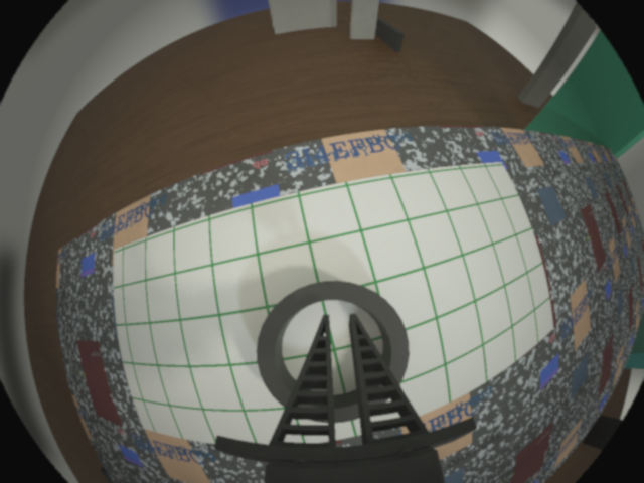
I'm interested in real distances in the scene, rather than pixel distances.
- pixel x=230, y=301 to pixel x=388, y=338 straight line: 12 centimeters
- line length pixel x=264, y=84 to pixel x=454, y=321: 173 centimeters
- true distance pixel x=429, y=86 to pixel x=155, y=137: 214 centimeters
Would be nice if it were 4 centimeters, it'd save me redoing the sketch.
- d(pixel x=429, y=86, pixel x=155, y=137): 214 centimeters
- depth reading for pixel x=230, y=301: 16 centimeters
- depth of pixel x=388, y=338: 13 centimeters
